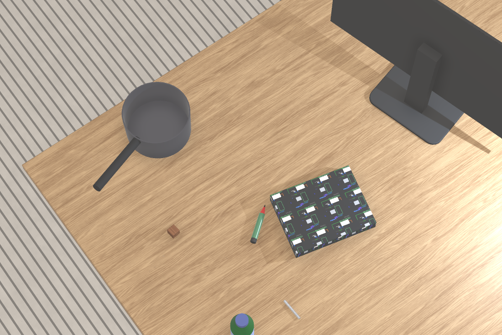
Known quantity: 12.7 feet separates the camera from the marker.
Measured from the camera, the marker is 12.7 feet away.
